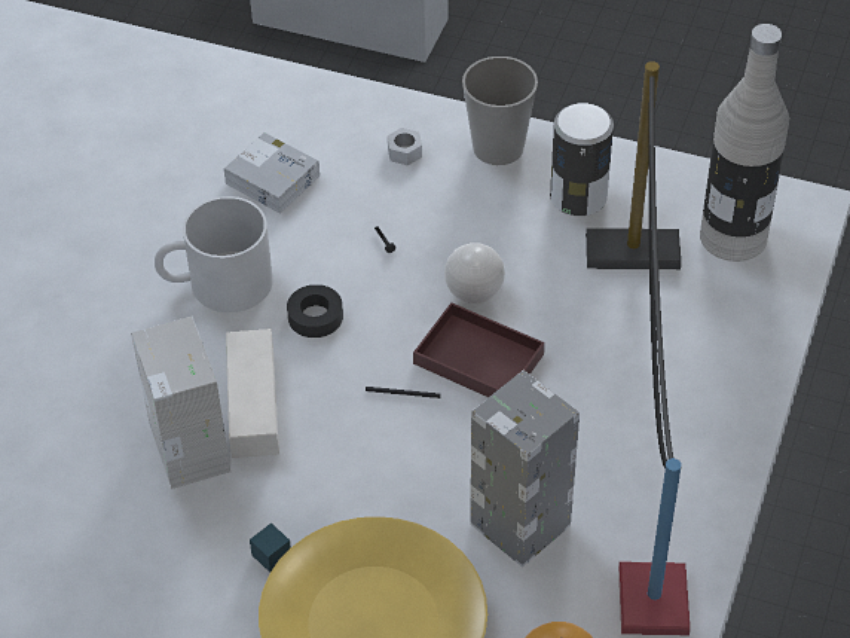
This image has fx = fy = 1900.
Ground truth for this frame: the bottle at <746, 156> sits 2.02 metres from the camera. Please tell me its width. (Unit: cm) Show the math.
Distance from the camera = 202.0 cm (as stated)
Opposite edges: (713, 137), (784, 147)
Size in pixels = √((784 − 713)² + (147 − 137)²) = 72 px
Real size = distance from the camera × size in pixels ÷ focal length = 202.0 × 72 ÷ 1900 = 7.7 cm
